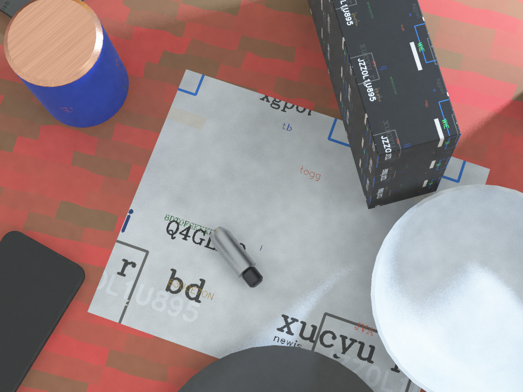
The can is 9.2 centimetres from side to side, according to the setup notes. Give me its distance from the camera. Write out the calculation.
Actual span = 9.2 cm (your figure)
Edges: (30, 91), (105, 31)
Apparent span = sqrt((105 - 30)^2 + (91 - 31)^2) = 96 px
Focal length ≈ 1010 px
Distance from the camera = focal length * actual span / apparent span = 1010 * 9.2 / 96 = 96.8 cm
